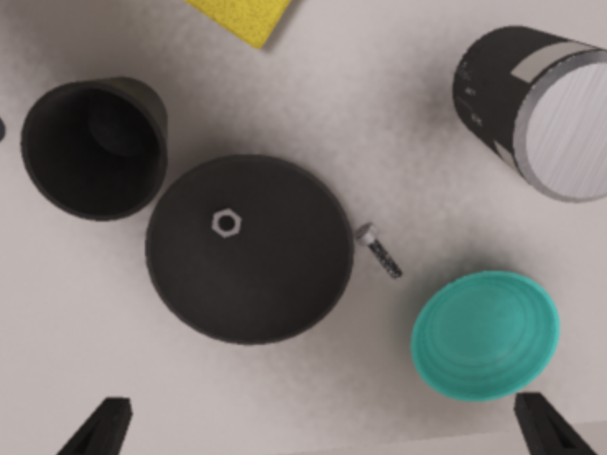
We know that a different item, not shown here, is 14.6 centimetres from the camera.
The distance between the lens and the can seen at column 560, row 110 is 29 centimetres.
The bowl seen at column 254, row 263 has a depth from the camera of 43.8 centimetres.
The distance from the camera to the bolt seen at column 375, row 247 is 43 centimetres.
